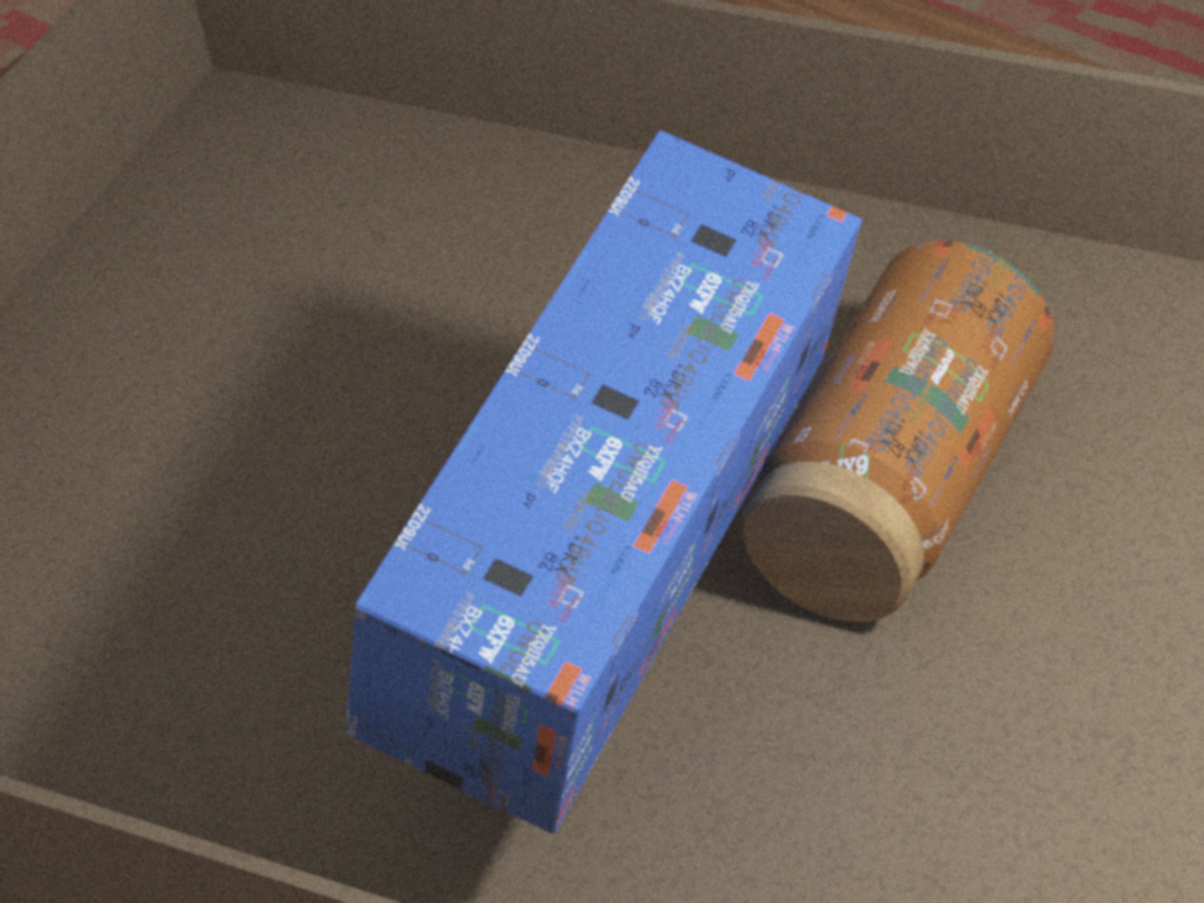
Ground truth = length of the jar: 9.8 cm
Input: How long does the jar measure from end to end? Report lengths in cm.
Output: 9.8 cm end to end.
